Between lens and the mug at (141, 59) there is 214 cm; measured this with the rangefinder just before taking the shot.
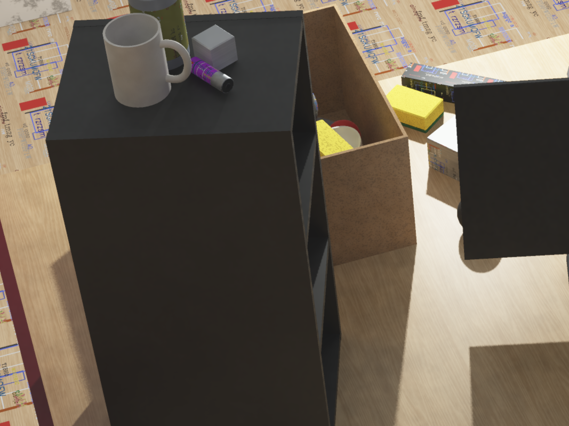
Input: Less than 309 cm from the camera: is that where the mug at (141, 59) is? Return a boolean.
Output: True
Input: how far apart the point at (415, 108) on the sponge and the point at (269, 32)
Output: About 66 cm
